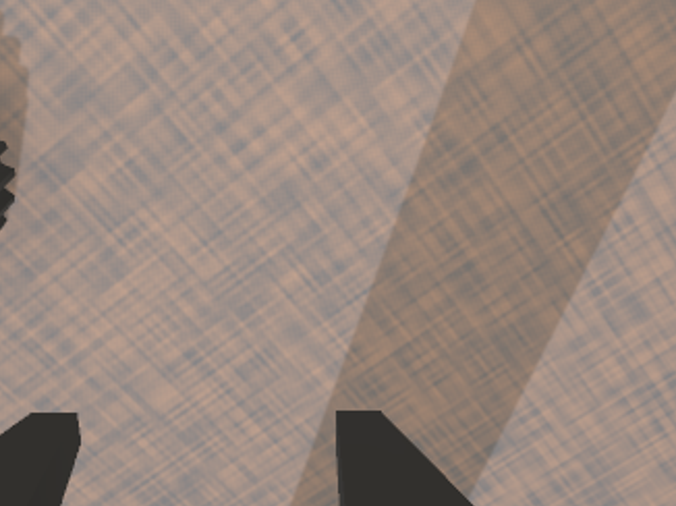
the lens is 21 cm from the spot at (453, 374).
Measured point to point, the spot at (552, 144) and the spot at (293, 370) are 9 cm apart.
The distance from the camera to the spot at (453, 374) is 21 cm.
